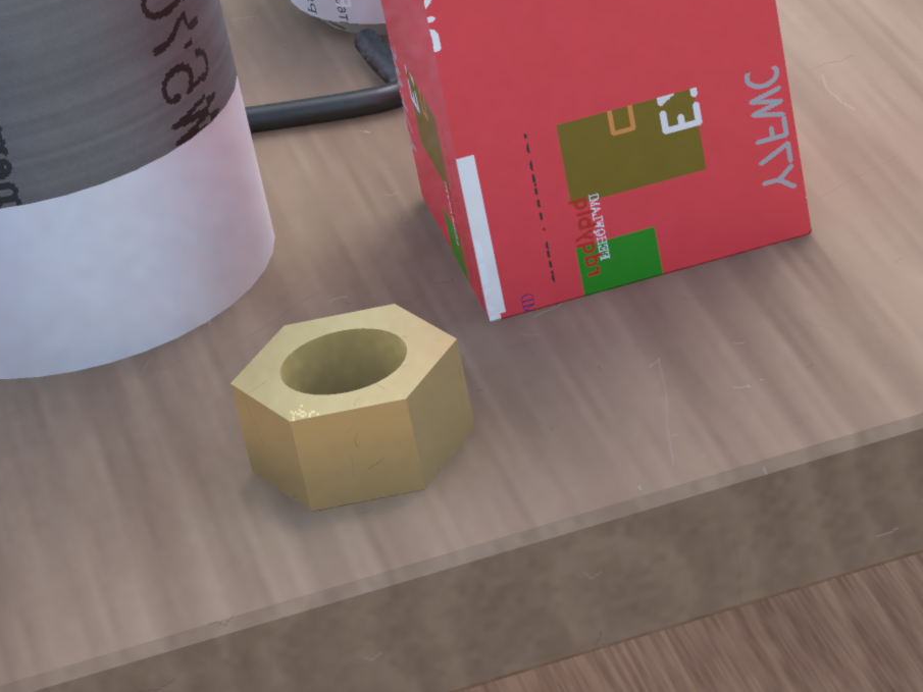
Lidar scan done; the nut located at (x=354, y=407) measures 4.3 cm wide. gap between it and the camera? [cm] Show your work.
Physical size = 4.3 cm (from the question)
Endpoints: (241, 429), (466, 385)
Apparent size = sqrt((466 - 241)**2 + (429 - 385)**2) = 229 px
Focal length ~ 3590 px
Depth = focal length * physical size / apparent size = 3590 * 4.3 / 229 = 67.4 cm
